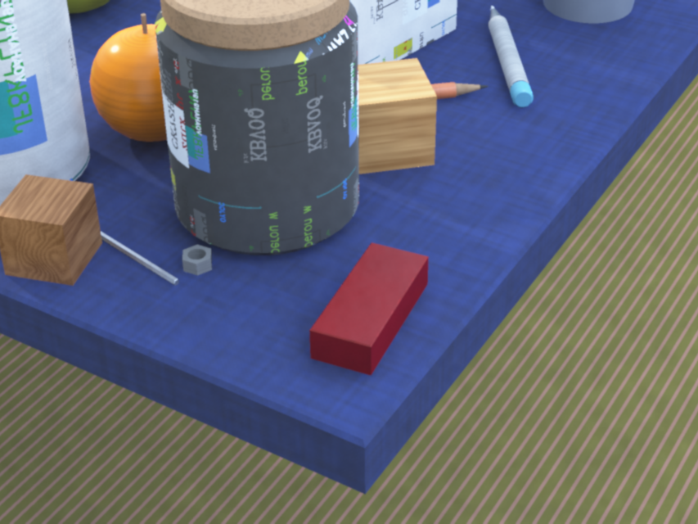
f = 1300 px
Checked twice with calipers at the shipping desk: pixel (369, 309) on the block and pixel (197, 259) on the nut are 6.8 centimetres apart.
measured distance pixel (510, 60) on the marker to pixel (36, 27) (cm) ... 20.2
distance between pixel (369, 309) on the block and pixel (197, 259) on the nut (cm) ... 6.8
